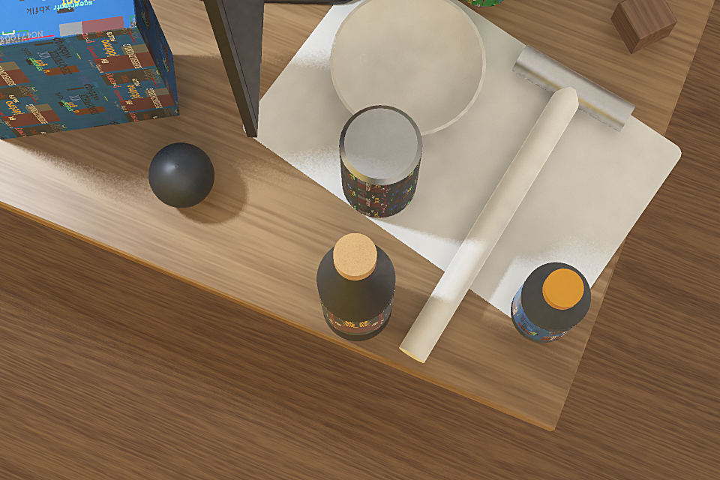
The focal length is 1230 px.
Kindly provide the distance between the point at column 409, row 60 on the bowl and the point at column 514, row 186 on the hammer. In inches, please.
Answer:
6 in
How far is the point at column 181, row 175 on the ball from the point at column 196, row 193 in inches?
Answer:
0.9 in
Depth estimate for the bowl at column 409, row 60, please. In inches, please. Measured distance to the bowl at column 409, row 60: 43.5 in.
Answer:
43.5 in
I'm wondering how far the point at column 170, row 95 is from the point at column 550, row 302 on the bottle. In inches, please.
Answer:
14.5 in
